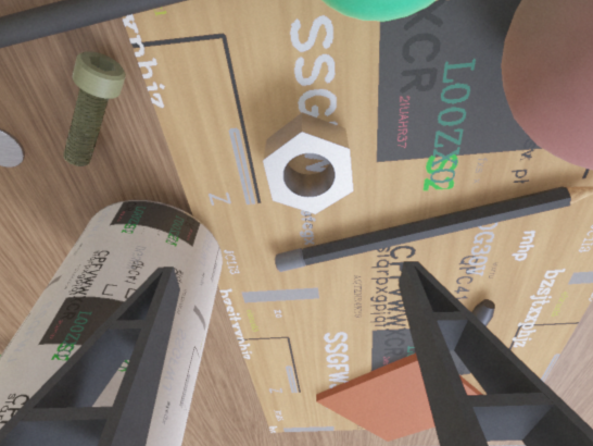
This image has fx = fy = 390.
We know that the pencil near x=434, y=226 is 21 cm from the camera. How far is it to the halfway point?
It works out to 10.5 cm.

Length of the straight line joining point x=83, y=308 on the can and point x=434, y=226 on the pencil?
The segment joining point x=83, y=308 on the can and point x=434, y=226 on the pencil has a length of 17.1 cm.

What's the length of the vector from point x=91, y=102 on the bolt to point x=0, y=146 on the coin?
The vector from point x=91, y=102 on the bolt to point x=0, y=146 on the coin has a length of 6.6 cm.

